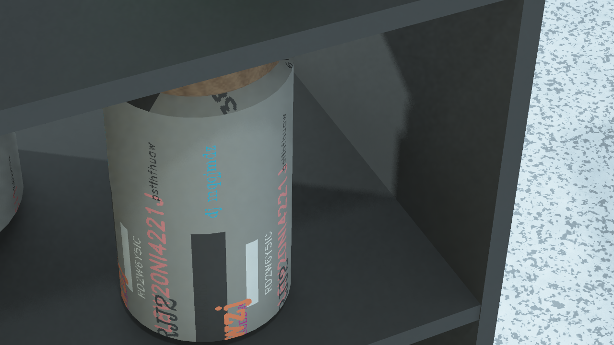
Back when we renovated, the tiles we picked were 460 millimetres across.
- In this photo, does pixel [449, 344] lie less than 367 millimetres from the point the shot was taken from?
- Nope.
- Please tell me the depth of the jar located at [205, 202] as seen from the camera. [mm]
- 471 millimetres.
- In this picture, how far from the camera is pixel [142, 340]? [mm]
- 523 millimetres.
